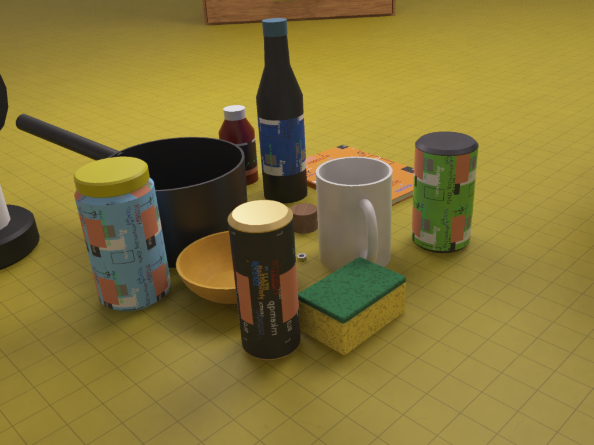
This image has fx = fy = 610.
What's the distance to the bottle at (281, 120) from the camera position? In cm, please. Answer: 77 cm
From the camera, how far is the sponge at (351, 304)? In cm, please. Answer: 54 cm
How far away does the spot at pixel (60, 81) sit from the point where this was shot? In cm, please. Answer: 150 cm
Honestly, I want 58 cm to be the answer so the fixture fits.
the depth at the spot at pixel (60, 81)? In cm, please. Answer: 150 cm
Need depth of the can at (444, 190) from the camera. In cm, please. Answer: 65 cm
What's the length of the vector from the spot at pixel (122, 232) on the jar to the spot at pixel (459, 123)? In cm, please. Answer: 70 cm
